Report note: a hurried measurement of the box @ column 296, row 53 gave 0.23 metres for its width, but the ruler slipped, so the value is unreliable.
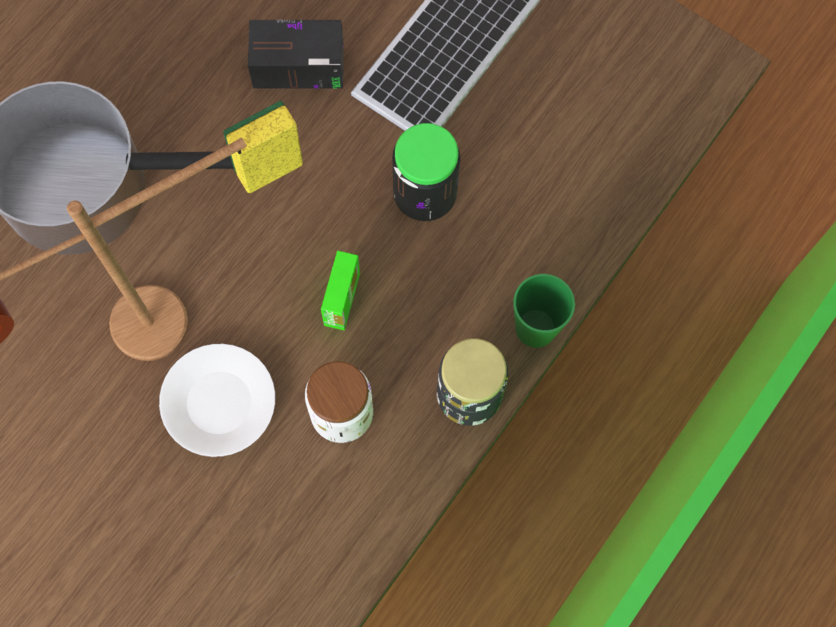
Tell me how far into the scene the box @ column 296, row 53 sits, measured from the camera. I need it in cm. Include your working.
Physical span ≈ 12.7 cm
Opposite edges: (248, 53), (343, 53)
Apparent span = 343 - 248 = 95 px
Focal length ≈ 1330 px
Distance from the camera = focal length × physical span / apparent span = 1330 × 12.7 / 95 = 177.8 cm
